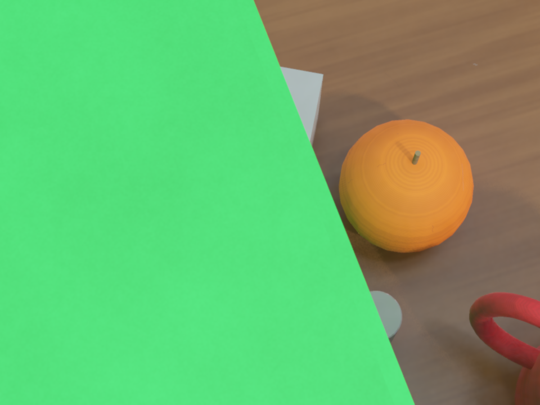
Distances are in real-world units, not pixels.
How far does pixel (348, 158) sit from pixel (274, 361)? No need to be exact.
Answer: Straight line: 0.25 m.
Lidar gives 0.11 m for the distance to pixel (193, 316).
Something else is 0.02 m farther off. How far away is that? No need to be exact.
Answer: It works out to 0.13 m.
